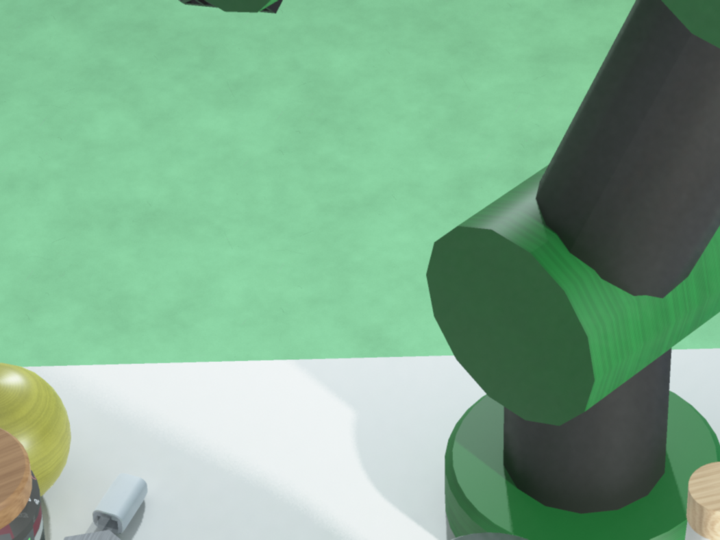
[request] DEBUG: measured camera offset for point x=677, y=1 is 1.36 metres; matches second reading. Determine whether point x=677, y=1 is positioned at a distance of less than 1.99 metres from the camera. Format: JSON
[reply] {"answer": true}
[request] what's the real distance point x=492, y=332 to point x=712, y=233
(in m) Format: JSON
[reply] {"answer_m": 0.12}
